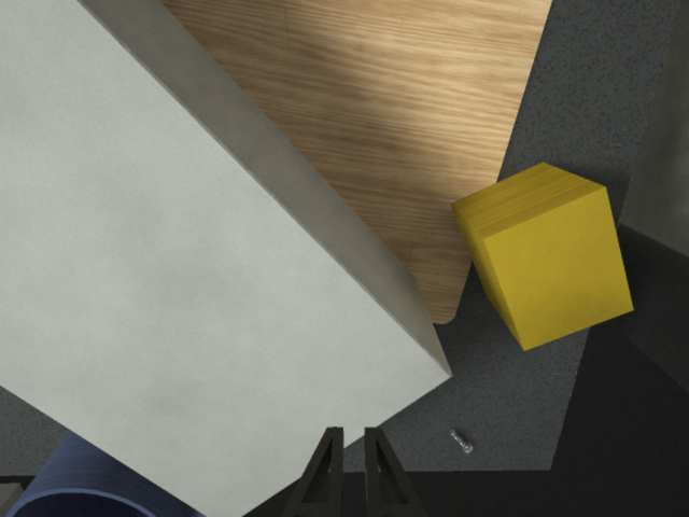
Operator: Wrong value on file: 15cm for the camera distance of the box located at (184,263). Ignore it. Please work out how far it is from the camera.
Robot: 14cm
